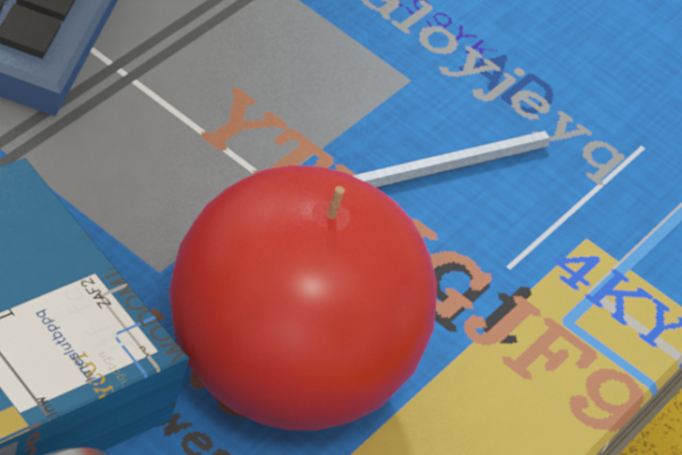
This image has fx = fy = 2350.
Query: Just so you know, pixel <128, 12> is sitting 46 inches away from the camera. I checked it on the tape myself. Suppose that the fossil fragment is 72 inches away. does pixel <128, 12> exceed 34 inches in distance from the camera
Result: Yes.
